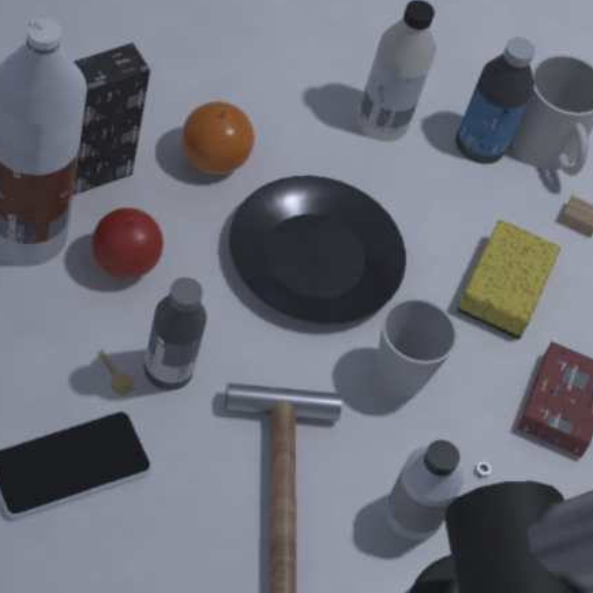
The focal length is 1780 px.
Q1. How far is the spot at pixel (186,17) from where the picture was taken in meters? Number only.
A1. 2

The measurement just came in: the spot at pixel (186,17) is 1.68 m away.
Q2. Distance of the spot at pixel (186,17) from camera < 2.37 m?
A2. Yes.

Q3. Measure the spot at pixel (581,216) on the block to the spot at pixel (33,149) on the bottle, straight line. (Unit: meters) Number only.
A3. 0.52

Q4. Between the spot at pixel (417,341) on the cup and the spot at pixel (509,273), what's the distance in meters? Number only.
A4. 0.11

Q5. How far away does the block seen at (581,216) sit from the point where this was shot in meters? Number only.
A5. 1.61

